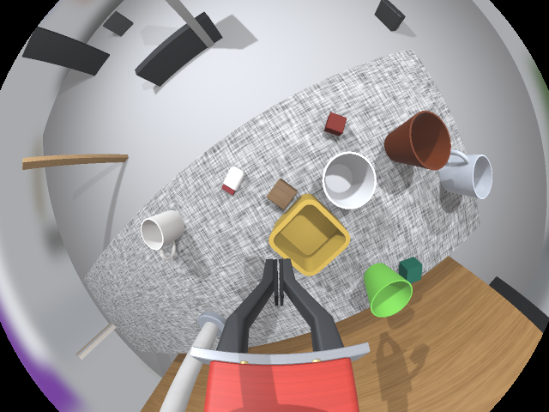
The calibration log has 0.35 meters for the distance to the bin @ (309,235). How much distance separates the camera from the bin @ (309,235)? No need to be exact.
0.35 meters.
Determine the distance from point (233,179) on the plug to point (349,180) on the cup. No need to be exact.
About 0.21 meters.
